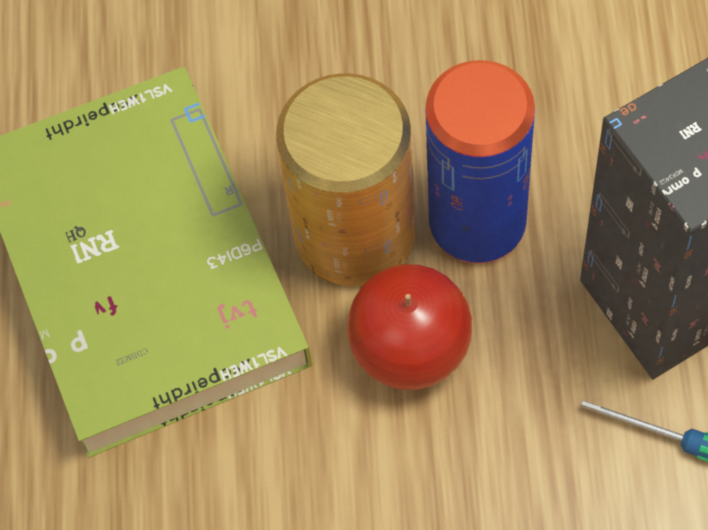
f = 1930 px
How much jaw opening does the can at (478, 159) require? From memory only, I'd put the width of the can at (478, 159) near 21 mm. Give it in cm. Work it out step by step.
Distance: about 95.8 cm
Opposite edges: (427, 161), (531, 161)
Apparent size = 531 - 427 = 104 px
Real size = distance * apparent size / focal length = 95.8 * 104 / 1930 = 5.2 cm
